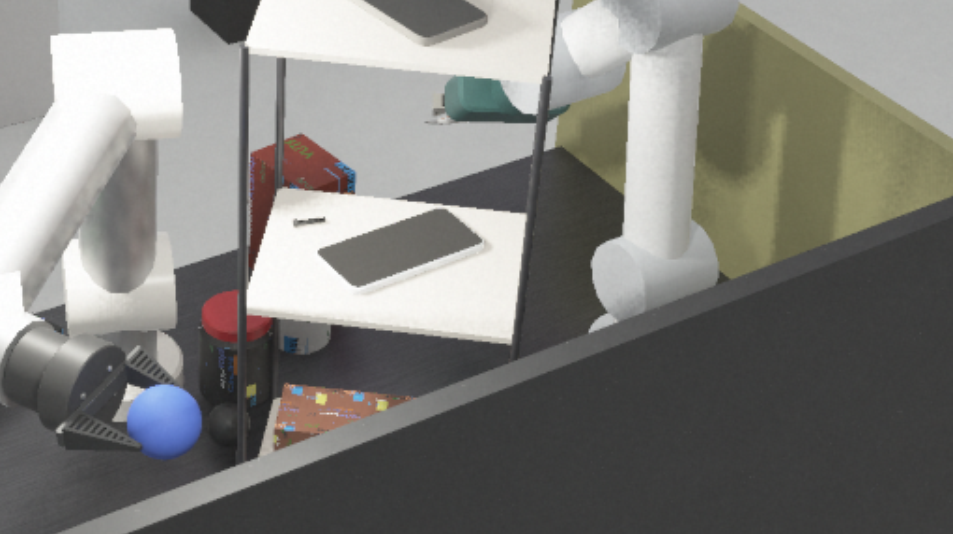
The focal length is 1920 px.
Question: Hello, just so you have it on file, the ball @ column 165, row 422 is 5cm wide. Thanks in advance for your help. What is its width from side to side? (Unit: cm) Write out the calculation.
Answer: Actual span ≈ 5.0 cm (your figure)
There's nothing to calculate: the width is 5.0 cm.
